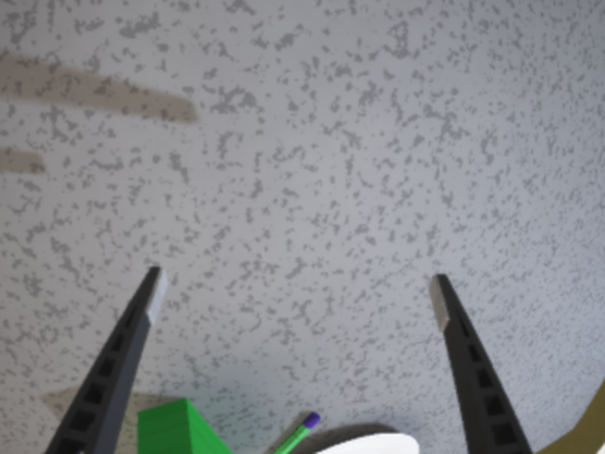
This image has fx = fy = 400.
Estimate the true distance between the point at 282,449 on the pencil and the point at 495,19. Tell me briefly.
approx 0.321 m

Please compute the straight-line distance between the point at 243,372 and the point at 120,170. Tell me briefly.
The distance is about 0.141 m.

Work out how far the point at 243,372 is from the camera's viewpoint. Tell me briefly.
Approximately 0.235 m.

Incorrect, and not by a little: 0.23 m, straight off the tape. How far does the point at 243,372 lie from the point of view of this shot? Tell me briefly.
0.23 m from the camera.

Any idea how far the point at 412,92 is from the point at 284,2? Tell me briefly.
0.078 m

